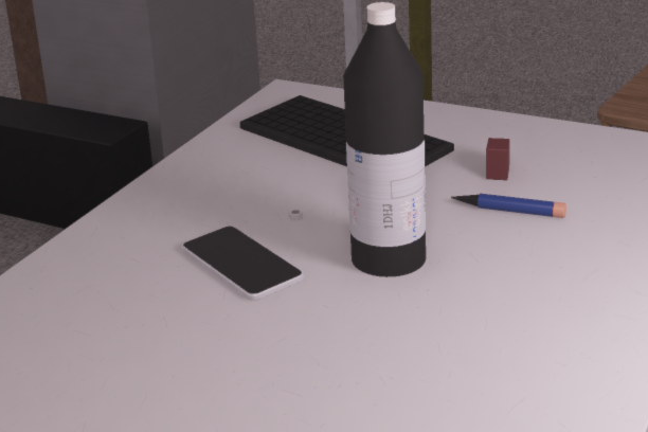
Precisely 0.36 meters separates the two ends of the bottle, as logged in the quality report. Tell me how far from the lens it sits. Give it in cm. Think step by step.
True size ≈ 36.0 cm (given)
Opposite edges: (381, 2), (386, 276)
Size in the image = √((386 - 381)² + (276 - 2)²) = 274 px
Focal length ≈ 1170 px
Depth = focal length × true size / size in the image = 1170 × 36.0 / 274 = 153.7 cm
